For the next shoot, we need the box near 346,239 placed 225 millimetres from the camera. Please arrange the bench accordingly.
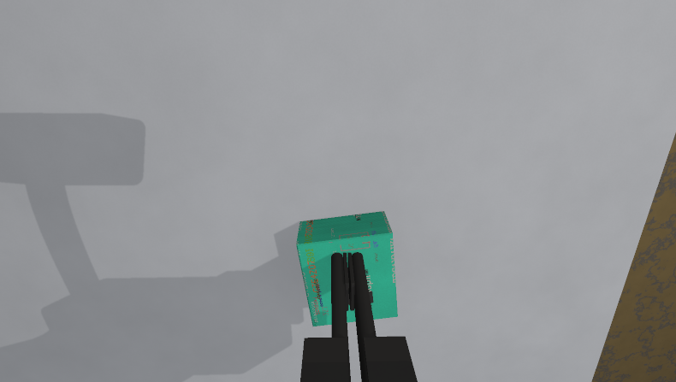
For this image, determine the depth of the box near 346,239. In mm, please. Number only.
179
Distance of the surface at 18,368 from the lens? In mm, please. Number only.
249
